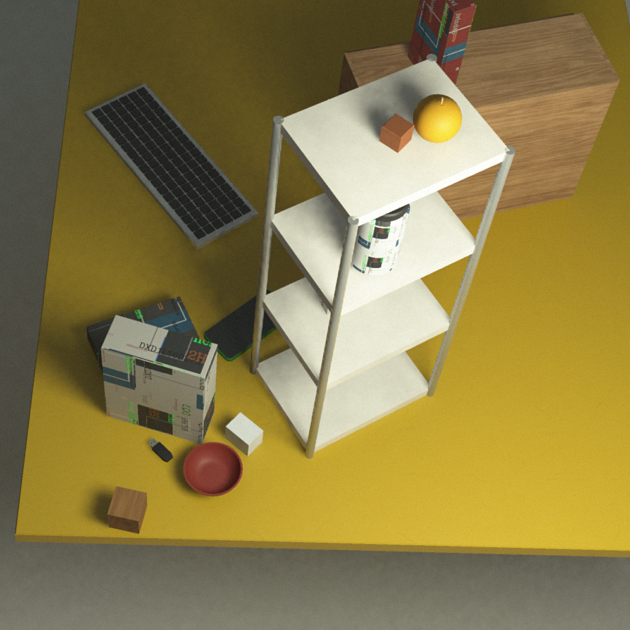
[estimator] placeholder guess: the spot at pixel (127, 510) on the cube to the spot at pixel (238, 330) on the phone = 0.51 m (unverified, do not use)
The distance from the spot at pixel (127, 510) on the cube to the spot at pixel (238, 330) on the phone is 0.38 m.
